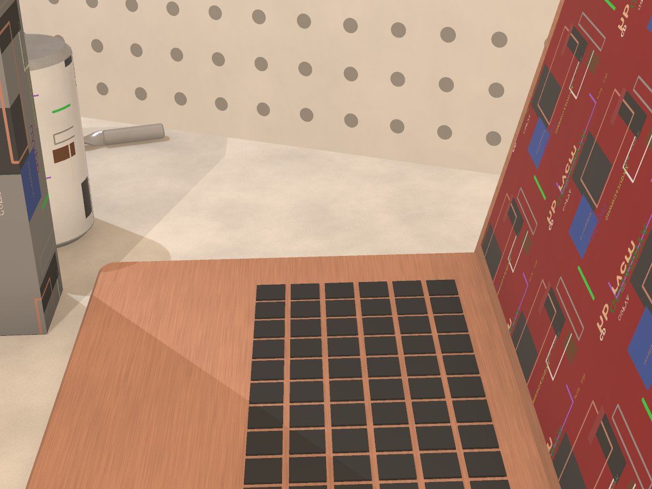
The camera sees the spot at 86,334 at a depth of 22 in.
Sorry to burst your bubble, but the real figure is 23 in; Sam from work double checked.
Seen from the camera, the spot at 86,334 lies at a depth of 23 in.
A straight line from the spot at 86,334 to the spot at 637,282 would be 12 in long.
